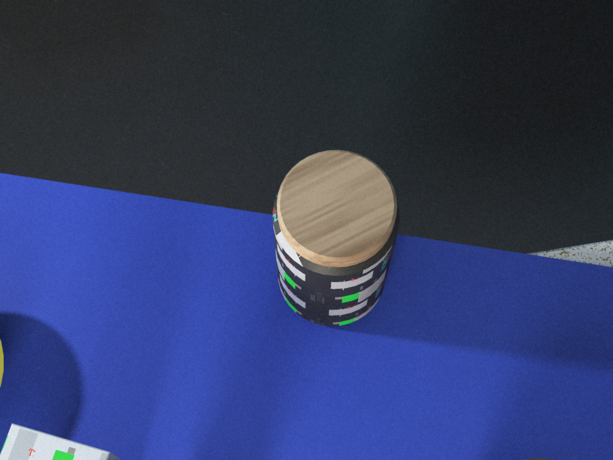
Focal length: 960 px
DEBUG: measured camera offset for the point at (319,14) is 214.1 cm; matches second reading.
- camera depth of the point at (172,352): 91.2 cm.
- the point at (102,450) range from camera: 74 cm.
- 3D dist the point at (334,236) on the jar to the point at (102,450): 24.3 cm.
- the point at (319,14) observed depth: 214.1 cm.
